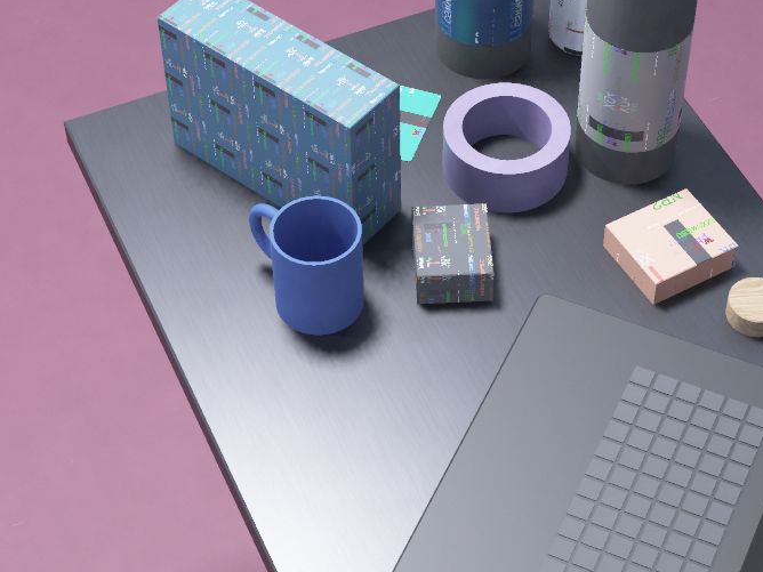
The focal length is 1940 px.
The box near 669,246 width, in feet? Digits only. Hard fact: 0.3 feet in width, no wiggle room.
0.3
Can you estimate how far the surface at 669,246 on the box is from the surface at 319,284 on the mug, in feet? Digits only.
1
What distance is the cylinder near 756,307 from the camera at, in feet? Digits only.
5.3
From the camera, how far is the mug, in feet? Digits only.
5.1
